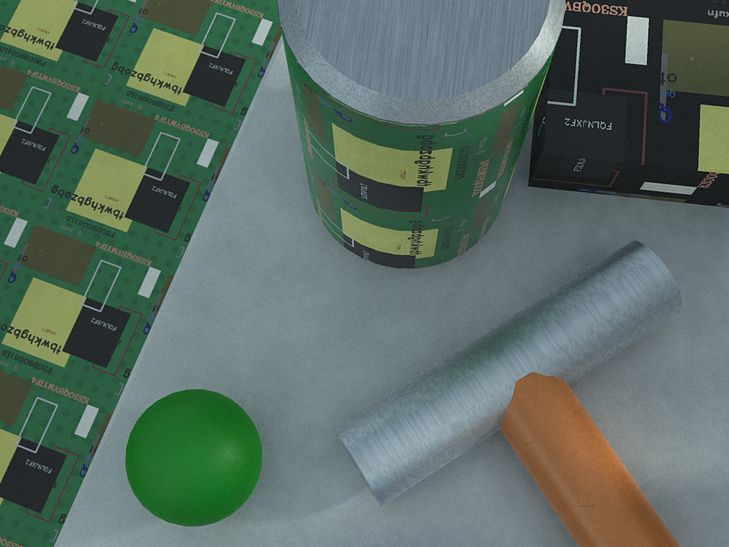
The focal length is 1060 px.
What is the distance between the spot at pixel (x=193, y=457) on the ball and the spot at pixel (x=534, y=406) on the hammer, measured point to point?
9.9 centimetres
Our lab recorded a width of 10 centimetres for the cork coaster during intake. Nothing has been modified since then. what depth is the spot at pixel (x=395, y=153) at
25 centimetres
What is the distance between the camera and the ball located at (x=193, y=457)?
29.1 centimetres
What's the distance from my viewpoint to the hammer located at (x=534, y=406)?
30.8 centimetres
